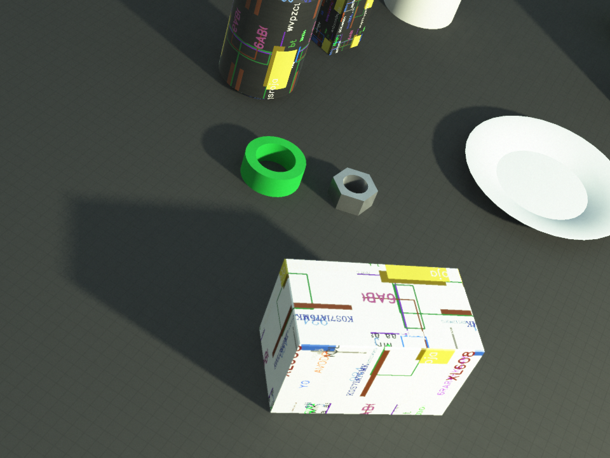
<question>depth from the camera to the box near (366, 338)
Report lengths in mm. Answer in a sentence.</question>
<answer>In camera coordinates, the box near (366, 338) has a depth of 551 mm.</answer>
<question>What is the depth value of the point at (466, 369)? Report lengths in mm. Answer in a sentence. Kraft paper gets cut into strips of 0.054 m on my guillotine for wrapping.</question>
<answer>The distance from the camera to the point at (466, 369) is 581 mm.</answer>
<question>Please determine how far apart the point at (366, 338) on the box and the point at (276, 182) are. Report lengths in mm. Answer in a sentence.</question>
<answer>Measured in 3D, the distance from the point at (366, 338) on the box to the point at (276, 182) is 196 mm.</answer>
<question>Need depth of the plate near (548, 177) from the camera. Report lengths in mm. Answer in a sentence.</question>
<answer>Measured from the camera, the plate near (548, 177) is 817 mm away.</answer>
